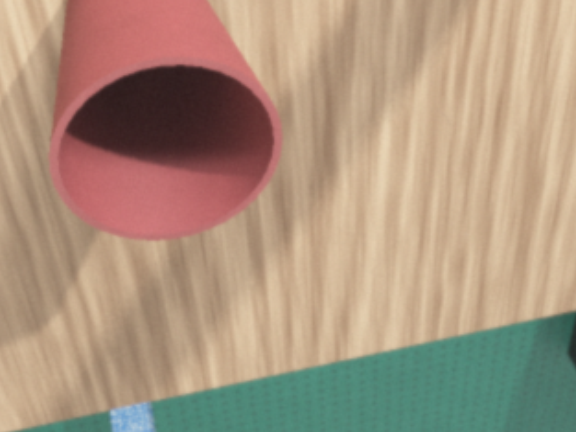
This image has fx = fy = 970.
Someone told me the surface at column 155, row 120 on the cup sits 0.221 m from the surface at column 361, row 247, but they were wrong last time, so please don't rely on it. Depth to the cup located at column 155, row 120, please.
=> 0.386 m
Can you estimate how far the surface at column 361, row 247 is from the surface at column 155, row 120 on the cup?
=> 0.174 m
